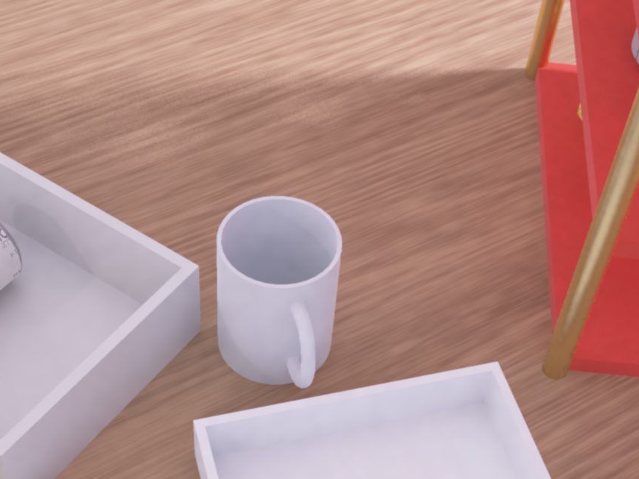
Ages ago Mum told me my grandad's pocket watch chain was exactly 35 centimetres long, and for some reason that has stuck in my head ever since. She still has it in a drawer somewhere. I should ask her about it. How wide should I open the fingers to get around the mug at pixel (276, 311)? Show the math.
Distance from the camera ≈ 82.5 cm
Opposite edges: (217, 283), (336, 296)
Size in pixels = √((336 - 217)² + (296 - 283)²) = 120 px
Focal length ≈ 1170 px
Real size = distance from the camera · size in pixels / focal length = 82.5 · 120 / 1170 = 8.5 cm
